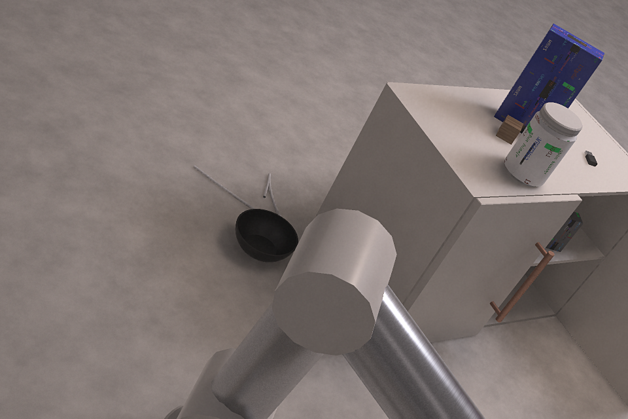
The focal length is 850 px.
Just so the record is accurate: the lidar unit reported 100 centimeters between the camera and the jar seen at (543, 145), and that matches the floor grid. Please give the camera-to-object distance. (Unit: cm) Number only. 100
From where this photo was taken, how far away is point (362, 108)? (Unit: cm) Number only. 159
